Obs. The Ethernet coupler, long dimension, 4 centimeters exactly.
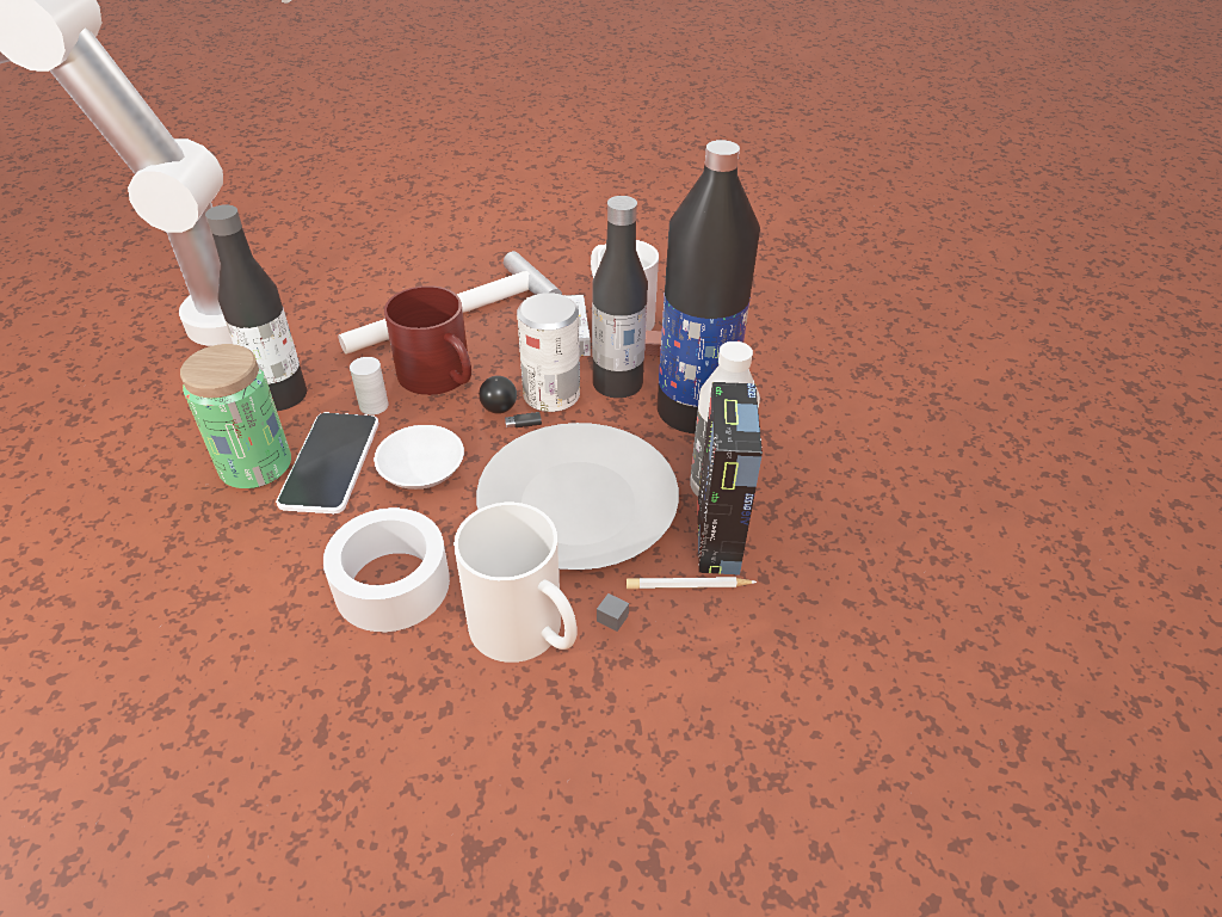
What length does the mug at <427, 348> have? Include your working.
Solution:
Distance from the camera: about 101.4 cm
Endpoints: (419, 287), (436, 393)
Span in pixels = sqrt((436 - 419)^2 + (393 - 287)^2) = 107 px
Focal length: about 870 px
Actual span = distance from the camera * span in pixels / focal length = 101.4 * 107 / 870 = 12.5 cm
